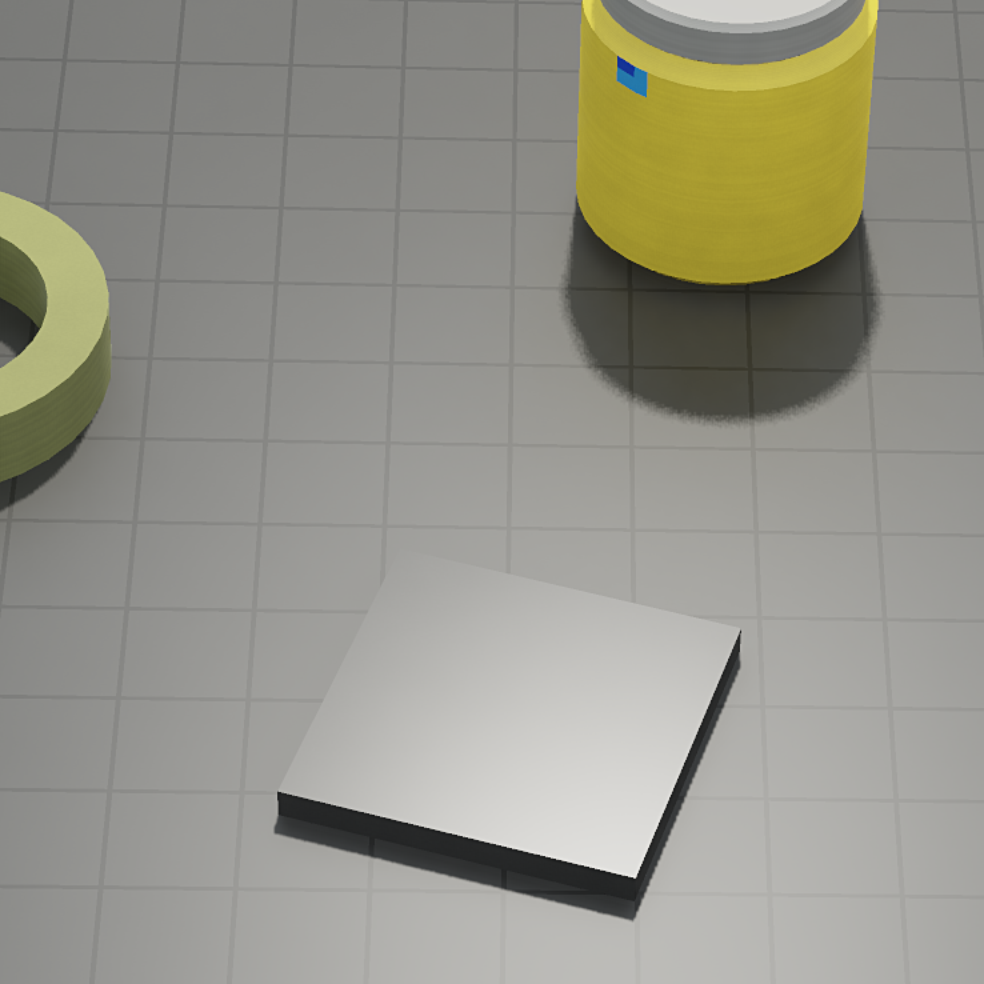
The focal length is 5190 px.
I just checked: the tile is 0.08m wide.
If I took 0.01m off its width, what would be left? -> 0.07m
